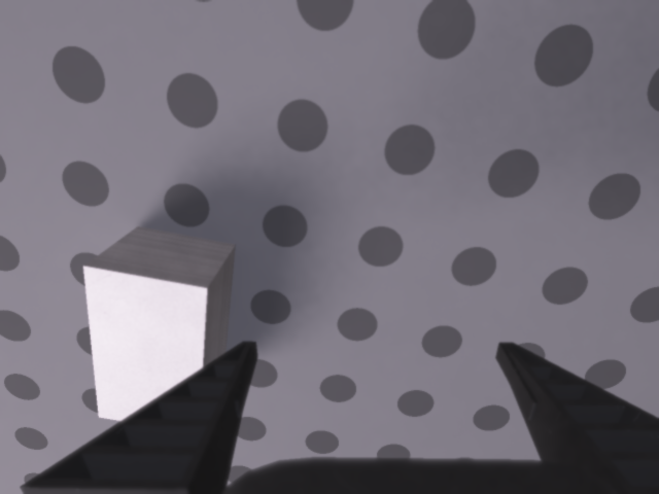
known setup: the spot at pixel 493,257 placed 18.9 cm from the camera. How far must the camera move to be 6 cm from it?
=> 12.9 cm
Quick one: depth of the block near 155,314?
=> 15.9 cm
